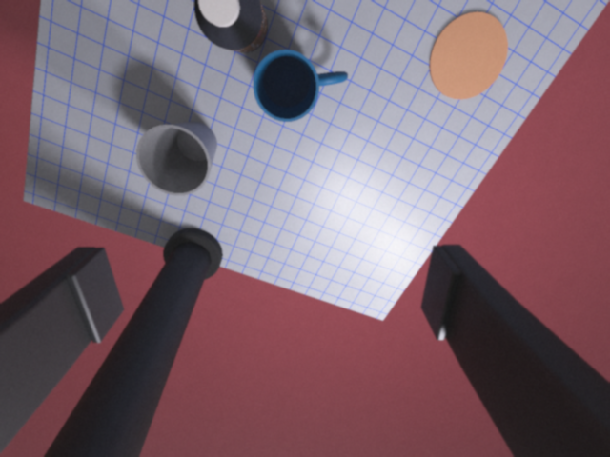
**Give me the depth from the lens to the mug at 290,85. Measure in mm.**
425

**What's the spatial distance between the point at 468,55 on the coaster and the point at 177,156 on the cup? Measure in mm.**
403

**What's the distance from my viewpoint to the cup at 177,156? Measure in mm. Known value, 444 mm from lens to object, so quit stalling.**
444

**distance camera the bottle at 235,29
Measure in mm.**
287

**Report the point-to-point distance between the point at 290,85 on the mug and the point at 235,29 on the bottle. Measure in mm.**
144

